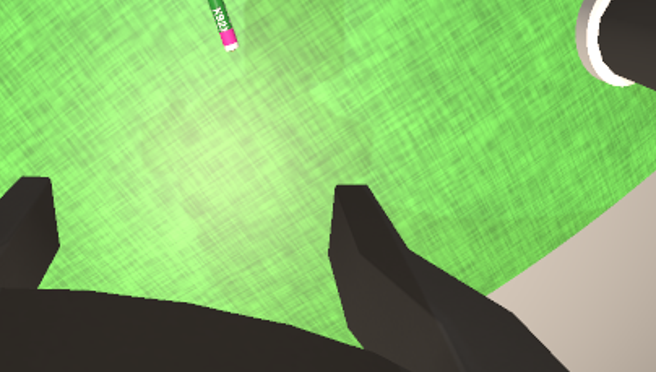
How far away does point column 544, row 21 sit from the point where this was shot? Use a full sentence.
Point column 544, row 21 sits 400 mm from the camera.

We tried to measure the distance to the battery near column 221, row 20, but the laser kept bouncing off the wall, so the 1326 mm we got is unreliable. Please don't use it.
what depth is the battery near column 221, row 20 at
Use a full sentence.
The camera is separated from the battery near column 221, row 20 by 353 mm.

